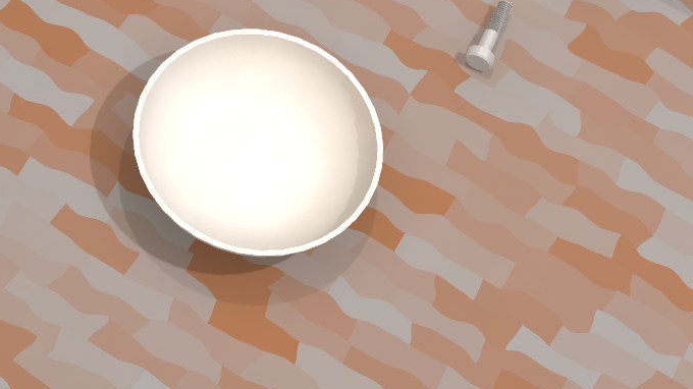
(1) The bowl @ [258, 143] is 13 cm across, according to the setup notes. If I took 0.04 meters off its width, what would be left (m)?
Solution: 0.09 meters
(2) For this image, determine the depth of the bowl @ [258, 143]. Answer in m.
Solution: 1.8 meters
